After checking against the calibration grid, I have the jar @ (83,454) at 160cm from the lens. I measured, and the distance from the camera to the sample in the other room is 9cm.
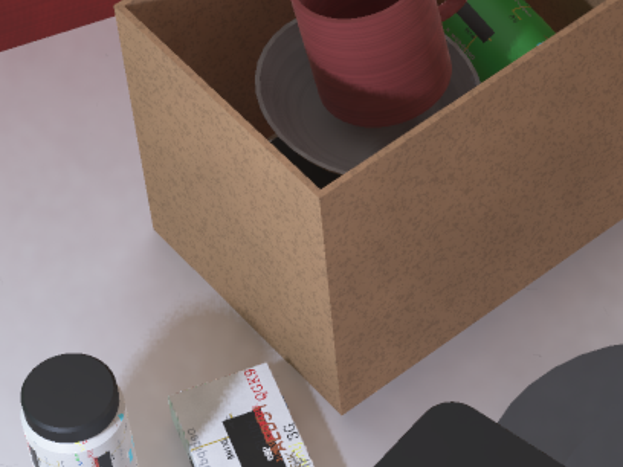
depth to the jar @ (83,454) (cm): 160
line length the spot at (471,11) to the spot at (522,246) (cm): 15
